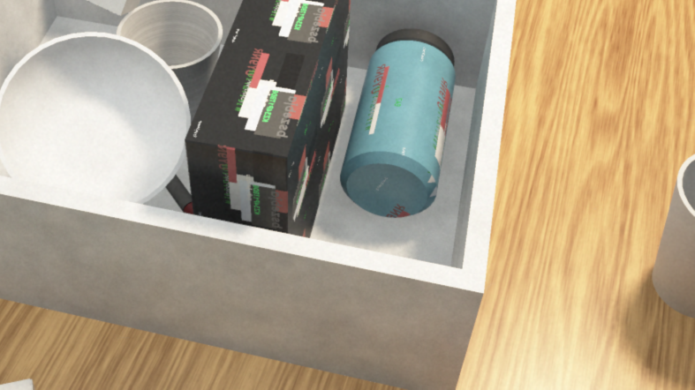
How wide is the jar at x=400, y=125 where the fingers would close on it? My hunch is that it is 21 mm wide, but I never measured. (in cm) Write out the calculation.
Depth: about 72.5 cm
Endpoints: (355, 115), (446, 130)
Size in pixels = sqrt((446 - 355)^2 + (130 - 115)^2) = 92 px
Focal length: about 990 px
Actual size = depth * size in pixels / focal length = 72.5 * 92 / 990 = 6.7 cm
